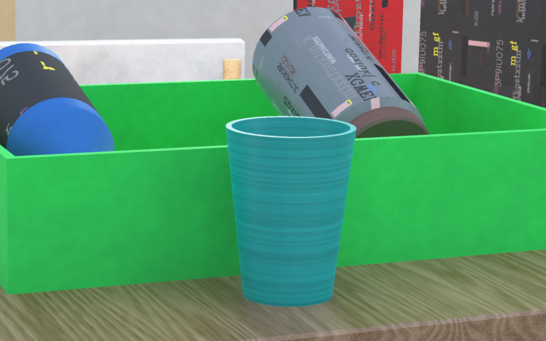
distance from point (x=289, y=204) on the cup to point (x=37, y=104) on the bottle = 20.9 cm
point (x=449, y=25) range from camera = 146.8 cm
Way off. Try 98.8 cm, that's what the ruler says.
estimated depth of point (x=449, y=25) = 98.8 cm
